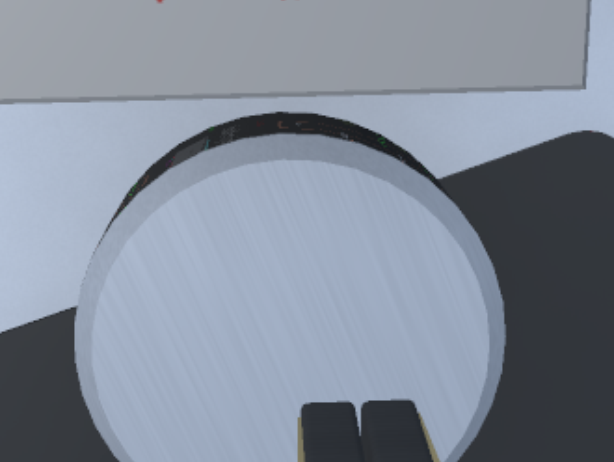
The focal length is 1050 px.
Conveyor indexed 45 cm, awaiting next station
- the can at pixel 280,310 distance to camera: 20 cm.
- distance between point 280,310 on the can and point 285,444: 2.8 cm.
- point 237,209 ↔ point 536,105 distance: 7.5 cm.
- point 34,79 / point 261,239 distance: 6.2 cm.
